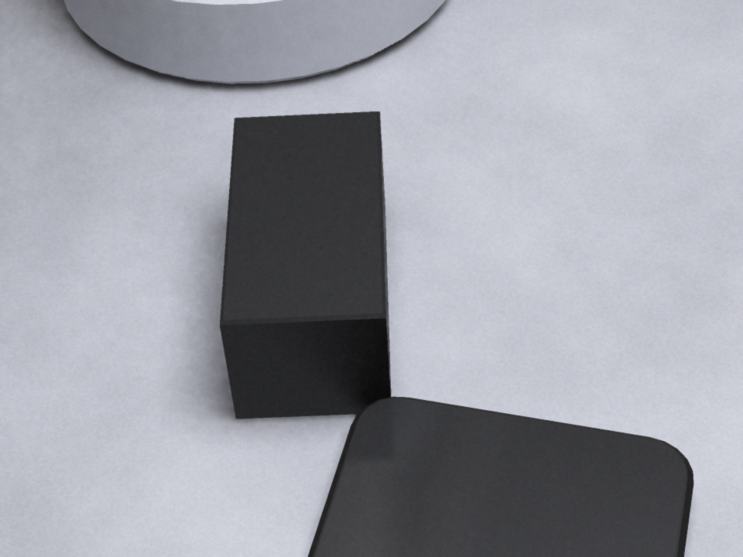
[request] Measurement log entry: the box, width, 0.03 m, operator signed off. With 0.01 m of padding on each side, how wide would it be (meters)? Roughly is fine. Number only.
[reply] 0.05
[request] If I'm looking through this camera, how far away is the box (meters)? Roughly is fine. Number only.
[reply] 0.29
